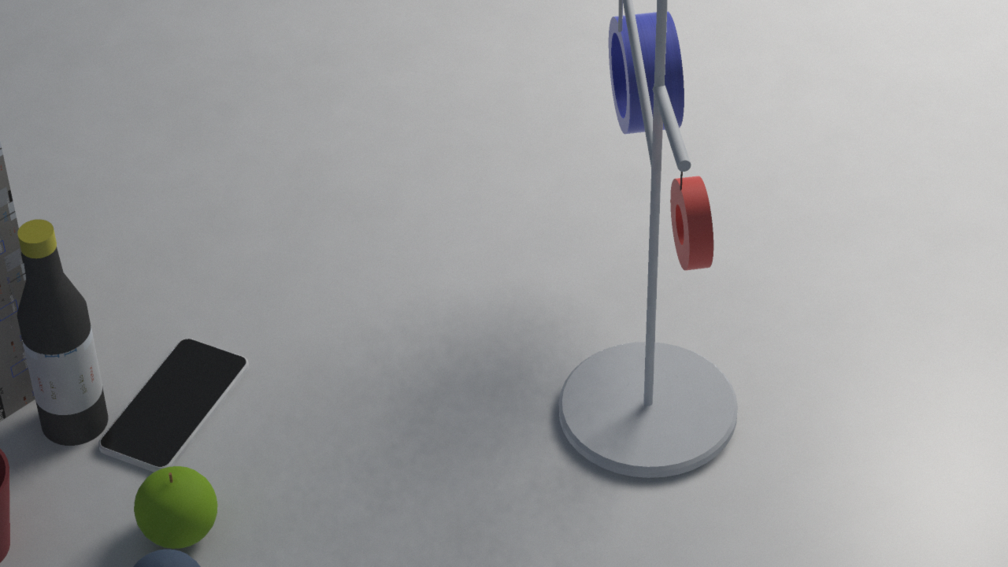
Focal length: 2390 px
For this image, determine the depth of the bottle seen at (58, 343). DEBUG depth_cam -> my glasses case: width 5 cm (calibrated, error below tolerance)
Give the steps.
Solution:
Physical size: about 5.9 cm
Endpoints: (22, 339), (91, 325)
Size in pixels = sqrt((91 - 22)^2 + (339 - 325)^2) = 70 px
Distance = focal length * physical size / size in pixels = 2390 * 5.9 / 70 = 201.4 cm
